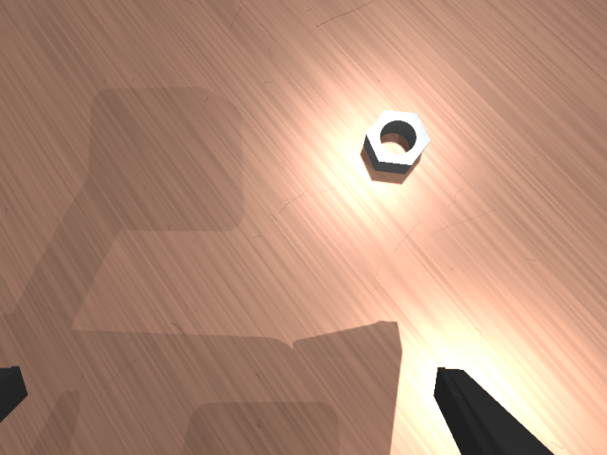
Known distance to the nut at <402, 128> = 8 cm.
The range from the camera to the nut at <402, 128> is 8 cm.
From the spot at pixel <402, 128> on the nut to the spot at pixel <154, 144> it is 6 cm.
